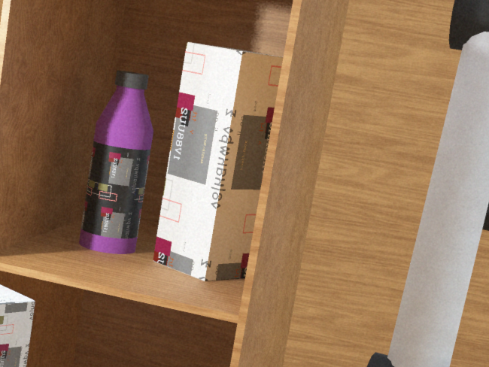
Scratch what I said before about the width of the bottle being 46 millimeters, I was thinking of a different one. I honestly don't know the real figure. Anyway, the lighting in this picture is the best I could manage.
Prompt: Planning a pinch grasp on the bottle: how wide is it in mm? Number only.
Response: 52

